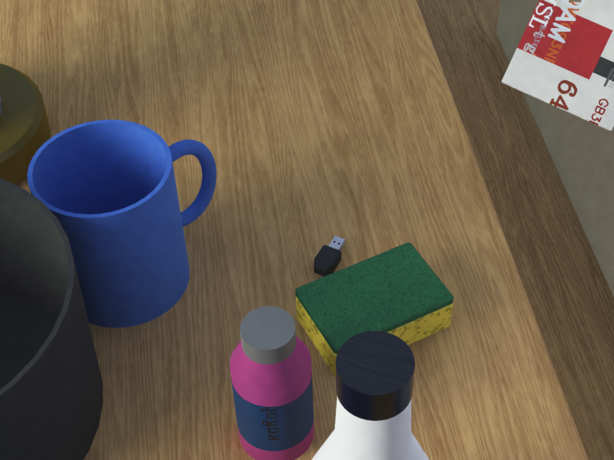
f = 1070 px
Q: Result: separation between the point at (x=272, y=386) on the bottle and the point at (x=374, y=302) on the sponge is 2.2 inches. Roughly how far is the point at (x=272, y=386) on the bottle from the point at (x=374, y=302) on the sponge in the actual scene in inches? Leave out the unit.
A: 2.2
